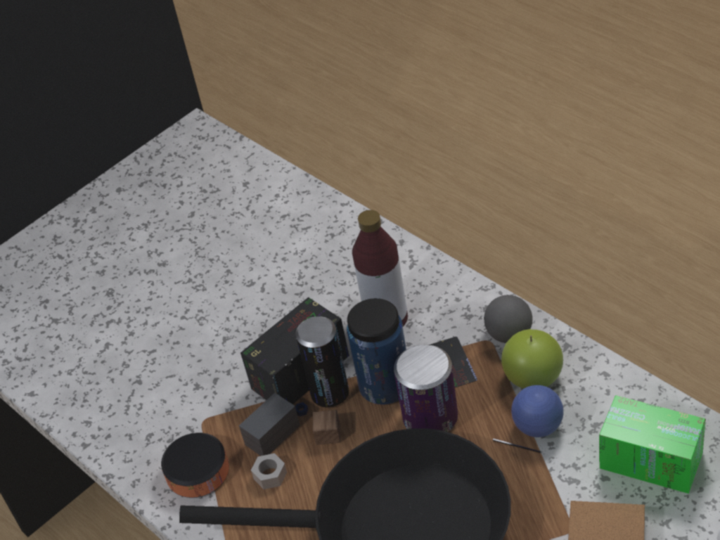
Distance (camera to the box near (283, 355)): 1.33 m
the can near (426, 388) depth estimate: 1.25 m
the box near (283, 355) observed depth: 1.33 m
